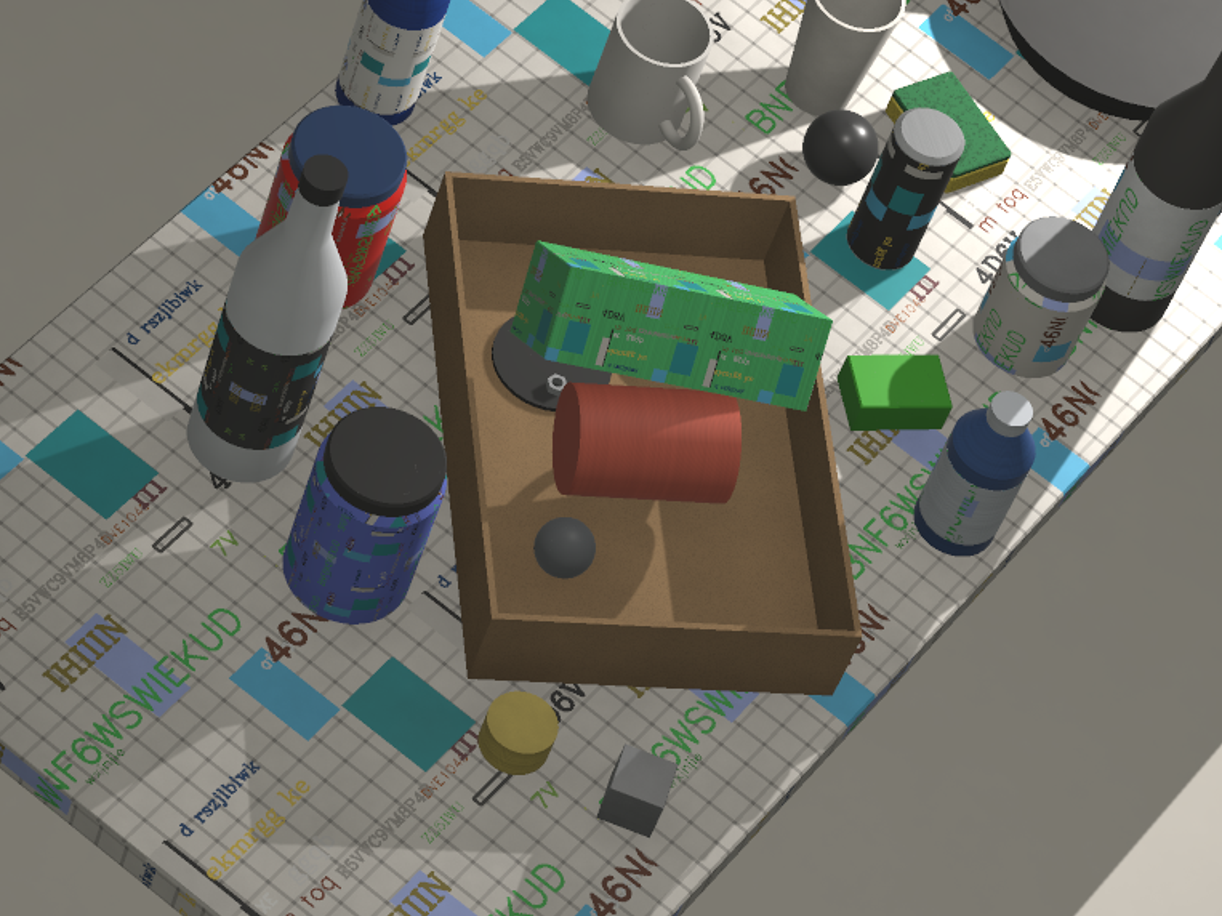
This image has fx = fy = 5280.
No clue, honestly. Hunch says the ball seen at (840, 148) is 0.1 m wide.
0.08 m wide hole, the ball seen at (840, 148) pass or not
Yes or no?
Yes.
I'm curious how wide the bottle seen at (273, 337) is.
About 0.07 m across.
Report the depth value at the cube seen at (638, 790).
Around 3.53 m.
